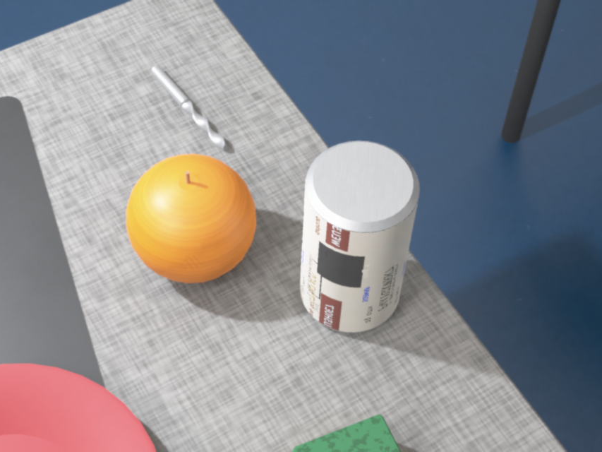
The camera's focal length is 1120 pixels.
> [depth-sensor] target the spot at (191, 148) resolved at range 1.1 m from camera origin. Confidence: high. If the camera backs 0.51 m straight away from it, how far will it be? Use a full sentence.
It works out to 1.61 m.
